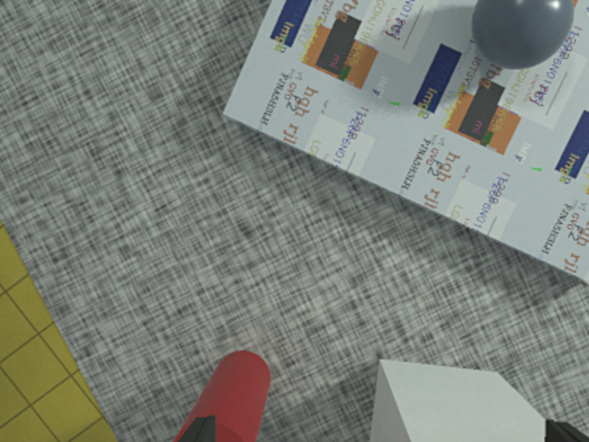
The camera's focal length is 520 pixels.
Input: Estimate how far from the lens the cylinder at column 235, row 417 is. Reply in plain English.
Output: 19.3 centimetres or so.
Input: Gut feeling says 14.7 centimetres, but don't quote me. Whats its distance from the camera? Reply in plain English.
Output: The depth is 19.3 centimetres.
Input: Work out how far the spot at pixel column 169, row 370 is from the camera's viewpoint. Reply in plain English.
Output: It's roughly 27.2 centimetres from the lens.
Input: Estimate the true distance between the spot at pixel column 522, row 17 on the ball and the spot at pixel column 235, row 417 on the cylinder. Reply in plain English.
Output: 18.7 centimetres or so.
